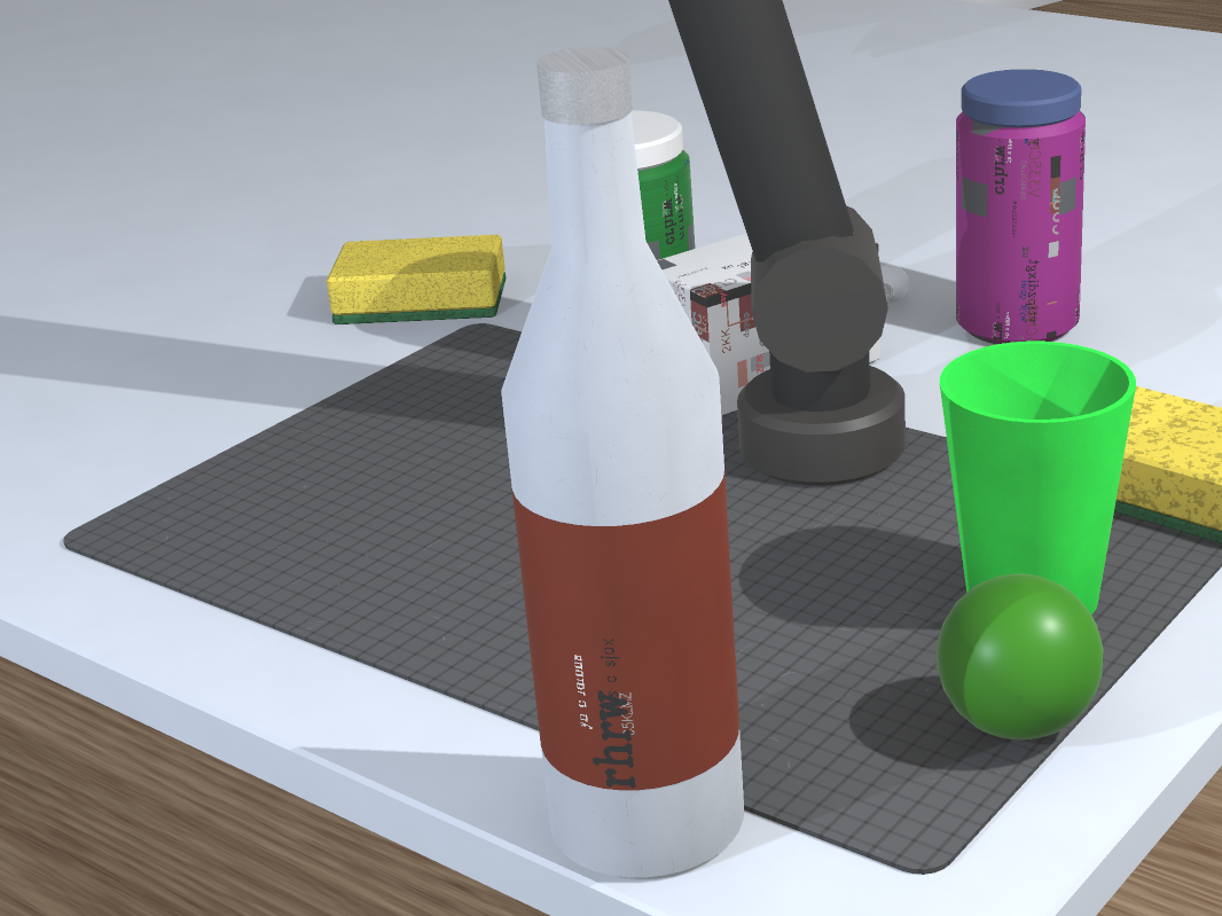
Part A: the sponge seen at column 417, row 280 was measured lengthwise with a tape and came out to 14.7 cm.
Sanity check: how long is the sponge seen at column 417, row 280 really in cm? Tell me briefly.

14.7 centimetres, as you mentioned.

